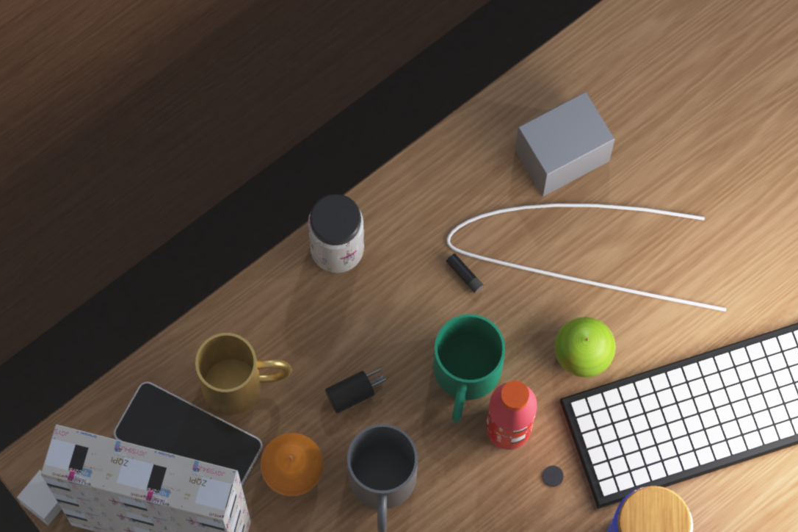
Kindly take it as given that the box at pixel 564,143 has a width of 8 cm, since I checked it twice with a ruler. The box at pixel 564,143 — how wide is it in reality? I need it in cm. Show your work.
Real span = 8.0 cm, as given
So the width is 8.0 cm.
